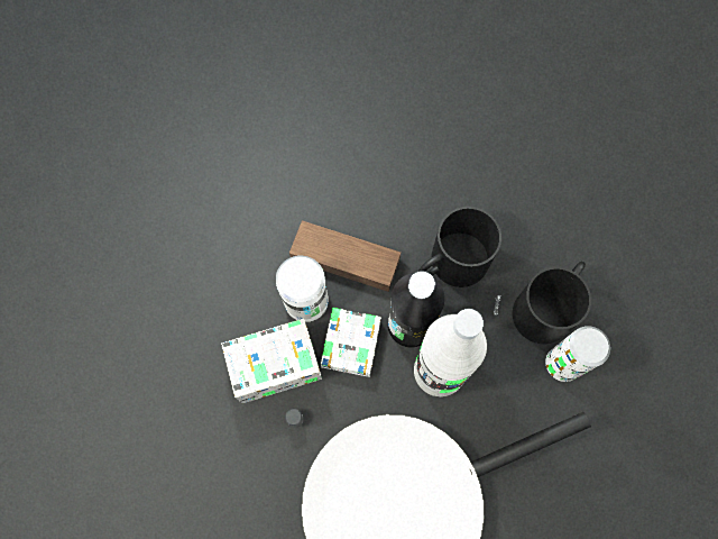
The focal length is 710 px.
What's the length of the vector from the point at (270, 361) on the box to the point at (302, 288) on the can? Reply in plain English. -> In the real scene, the point at (270, 361) on the box and the point at (302, 288) on the can are separated by 114 mm, point to point.
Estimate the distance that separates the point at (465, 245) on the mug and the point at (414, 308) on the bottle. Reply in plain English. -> The straight-line distance between the point at (465, 245) on the mug and the point at (414, 308) on the bottle is 243 mm.
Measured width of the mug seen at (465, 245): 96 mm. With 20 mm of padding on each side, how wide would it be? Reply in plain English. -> That comes to 136 mm.
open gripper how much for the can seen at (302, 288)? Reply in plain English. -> The width of the can seen at (302, 288) is 60 mm.
